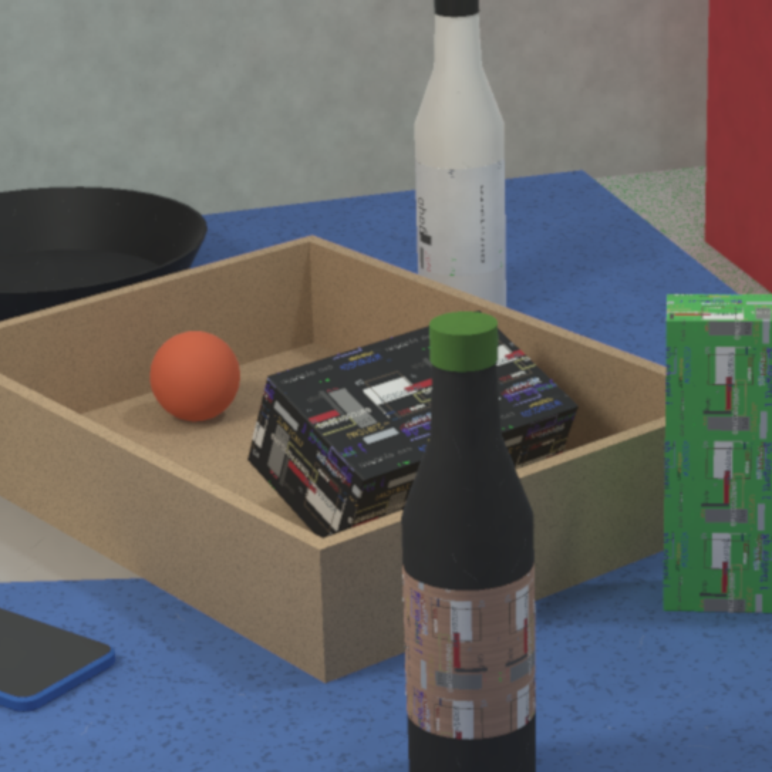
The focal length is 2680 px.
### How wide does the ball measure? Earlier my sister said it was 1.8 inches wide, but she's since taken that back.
2.2 inches.

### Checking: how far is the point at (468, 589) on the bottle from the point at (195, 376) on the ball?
19.5 inches.

